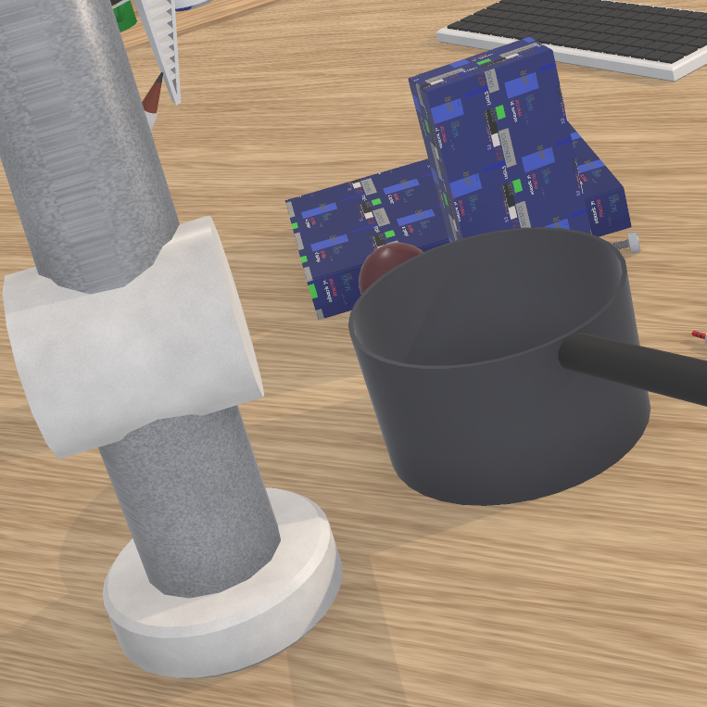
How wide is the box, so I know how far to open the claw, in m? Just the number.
0.1

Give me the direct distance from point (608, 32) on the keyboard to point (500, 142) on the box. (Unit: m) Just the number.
0.56

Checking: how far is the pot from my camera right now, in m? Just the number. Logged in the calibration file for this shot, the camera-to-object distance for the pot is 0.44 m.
0.44

